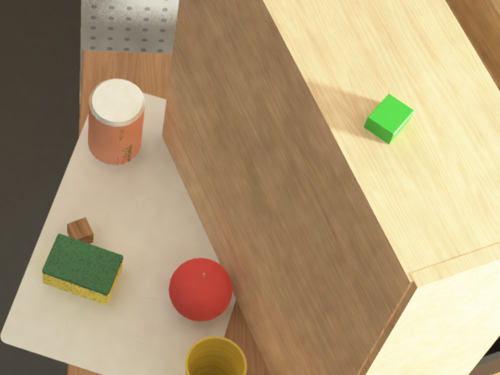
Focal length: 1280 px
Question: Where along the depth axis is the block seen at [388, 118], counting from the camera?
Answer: approx. 1165 millimeters

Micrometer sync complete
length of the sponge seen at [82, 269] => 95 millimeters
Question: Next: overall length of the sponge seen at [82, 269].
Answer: 95 millimeters

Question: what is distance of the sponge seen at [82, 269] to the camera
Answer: approx. 1658 millimeters

